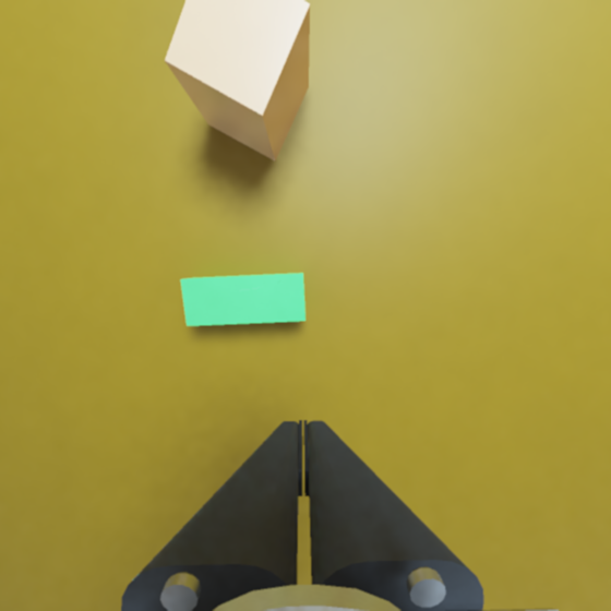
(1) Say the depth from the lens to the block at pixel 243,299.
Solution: It's about 172 millimeters away.
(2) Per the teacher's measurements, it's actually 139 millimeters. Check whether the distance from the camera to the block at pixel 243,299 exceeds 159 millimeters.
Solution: No.
